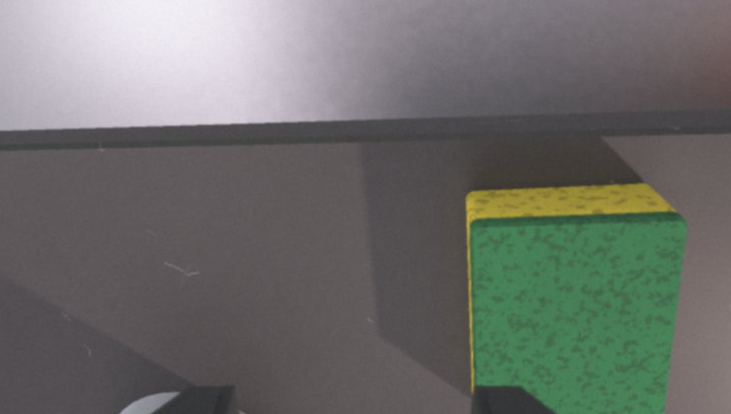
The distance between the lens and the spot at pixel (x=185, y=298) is 22.3 centimeters.
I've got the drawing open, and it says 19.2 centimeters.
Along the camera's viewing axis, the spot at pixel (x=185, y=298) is 19.2 centimeters out.
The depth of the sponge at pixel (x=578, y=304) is 14.3 centimeters.
